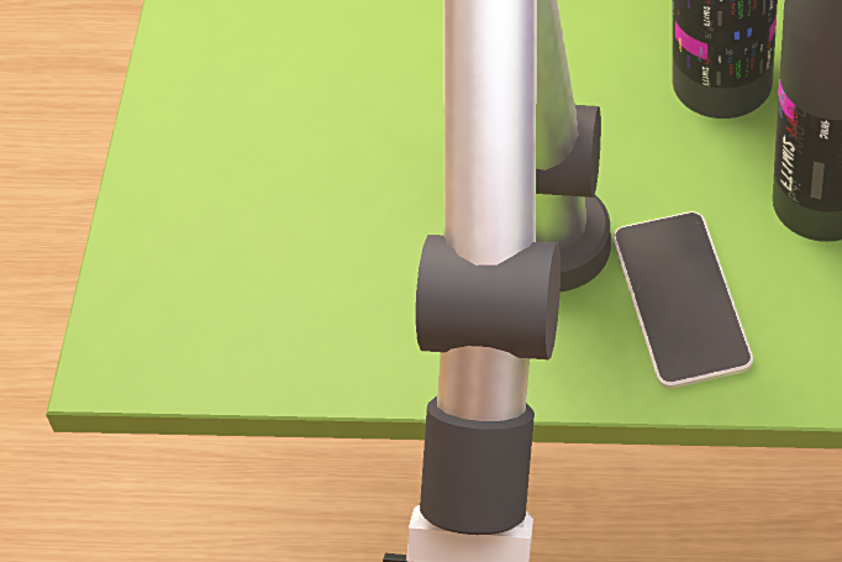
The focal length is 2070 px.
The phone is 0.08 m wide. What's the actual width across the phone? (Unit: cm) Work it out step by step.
Actual size = 8.0 cm, as given
Answer: 8.0 cm
